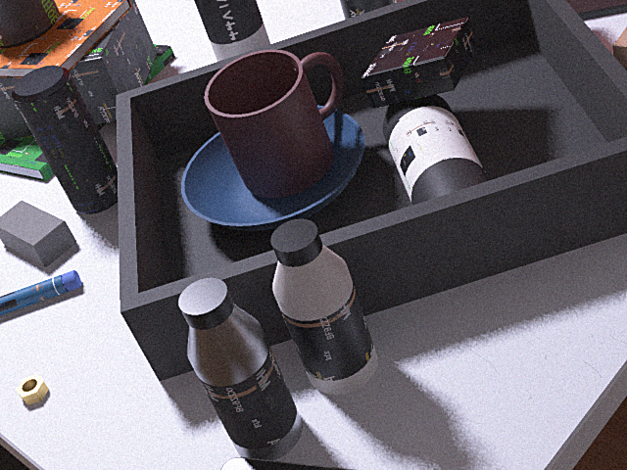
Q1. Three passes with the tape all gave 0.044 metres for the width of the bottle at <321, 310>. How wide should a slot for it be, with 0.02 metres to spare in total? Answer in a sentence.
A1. It works out to 0.064 metres.

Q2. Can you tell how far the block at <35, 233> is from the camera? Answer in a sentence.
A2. The depth of the block at <35, 233> is 0.779 metres.

